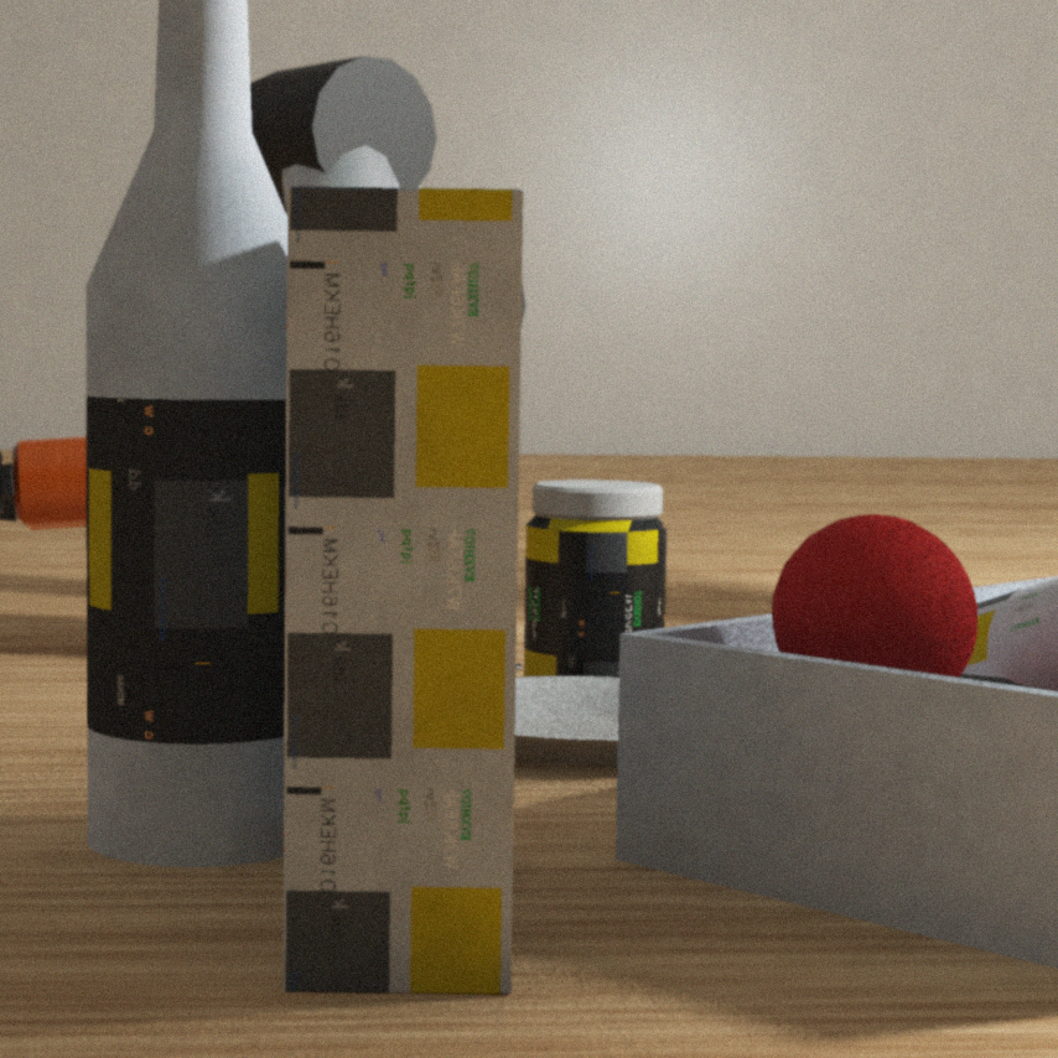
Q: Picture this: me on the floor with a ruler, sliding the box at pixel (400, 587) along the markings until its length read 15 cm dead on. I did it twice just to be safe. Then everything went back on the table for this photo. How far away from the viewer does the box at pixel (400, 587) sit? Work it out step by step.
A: Actual size = 15.0 cm (your figure)
Opposite edges: (398, 992), (405, 187)
Size in the image = sqrt((405 - 398)^2 + (992 - 187)^2) = 805 px
Focal length ≈ 2110 px
Depth = focal length * actual size / size in the image = 2110 * 15.0 / 805 = 39.3 cm
